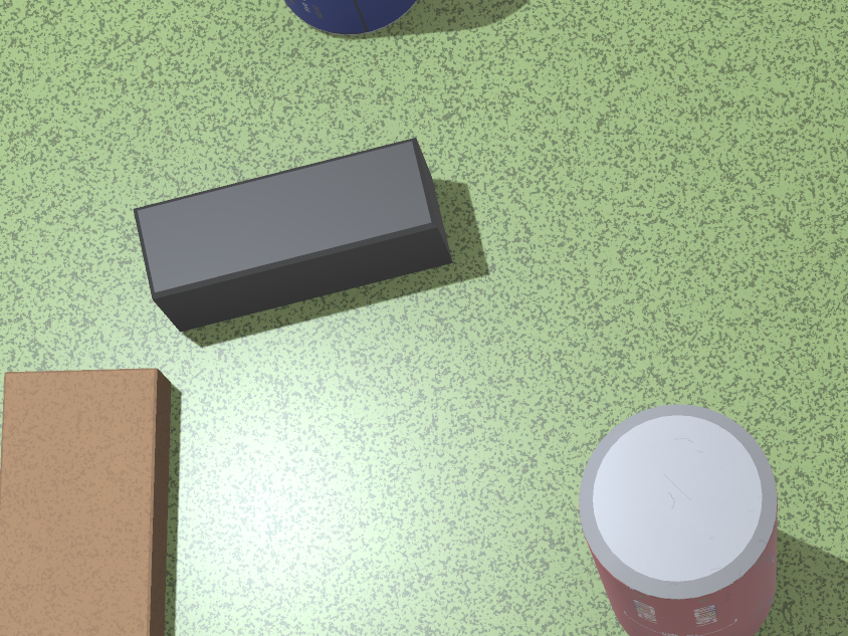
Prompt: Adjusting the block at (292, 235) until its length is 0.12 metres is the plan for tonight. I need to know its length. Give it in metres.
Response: 0.093 metres.

